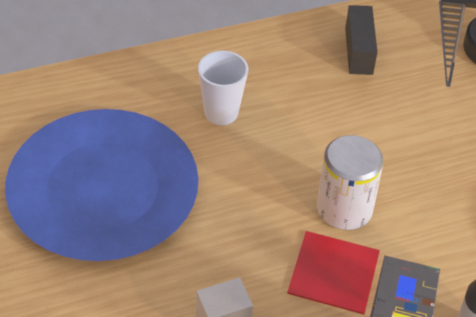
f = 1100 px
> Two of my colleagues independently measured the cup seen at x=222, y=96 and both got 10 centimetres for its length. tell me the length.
That's given as 10 centimetres.
